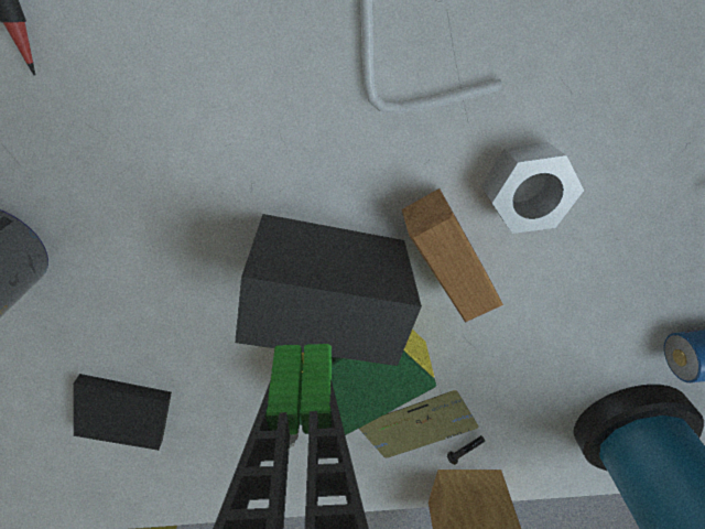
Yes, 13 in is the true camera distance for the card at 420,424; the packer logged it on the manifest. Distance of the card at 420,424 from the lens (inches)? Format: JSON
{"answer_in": 13}
